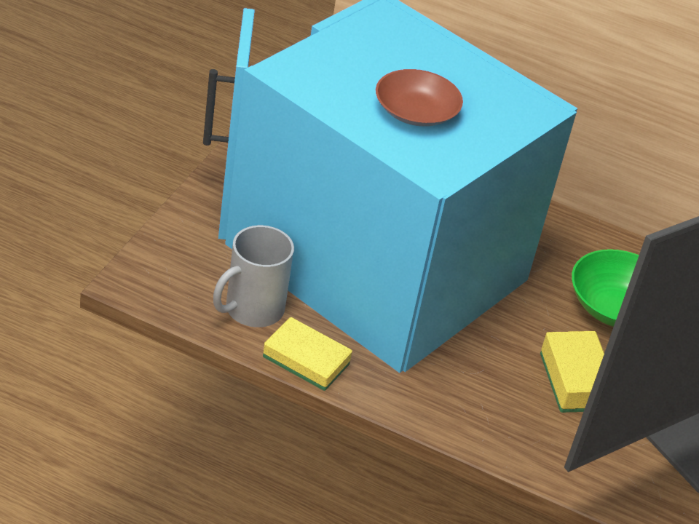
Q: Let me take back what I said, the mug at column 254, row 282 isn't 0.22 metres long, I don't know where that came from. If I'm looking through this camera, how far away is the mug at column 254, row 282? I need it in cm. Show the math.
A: Physical span: about 12.8 cm
Endpoints: (245, 324), (260, 225)
Apparent span = sqrt((260 - 245)^2 + (324 - 225)^2) = 100 px
Focal length: about 1550 px
Depth = focal length * physical span / apparent span = 1550 * 12.8 / 100 = 198.4 cm
